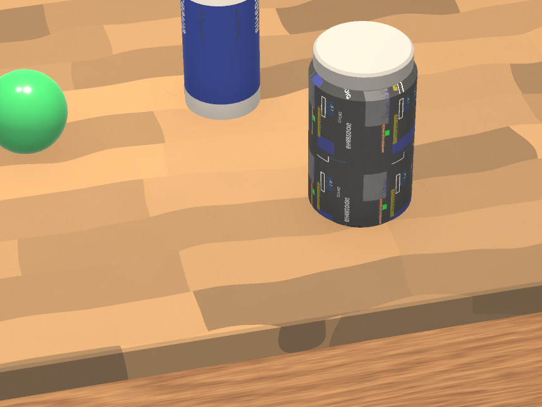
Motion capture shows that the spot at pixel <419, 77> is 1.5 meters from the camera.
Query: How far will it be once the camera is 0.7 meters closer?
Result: 0.8 meters.
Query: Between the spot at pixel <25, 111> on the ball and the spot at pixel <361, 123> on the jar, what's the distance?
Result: 0.27 meters.
